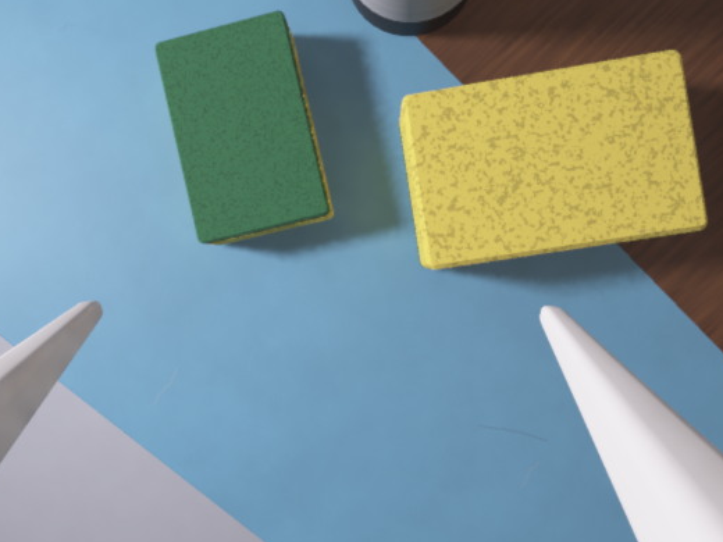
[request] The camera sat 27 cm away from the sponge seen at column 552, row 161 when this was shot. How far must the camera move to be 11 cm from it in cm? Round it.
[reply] 16 cm.
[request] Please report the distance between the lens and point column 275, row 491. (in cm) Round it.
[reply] 33 cm.
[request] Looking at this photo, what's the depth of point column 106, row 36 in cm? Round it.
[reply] 33 cm.
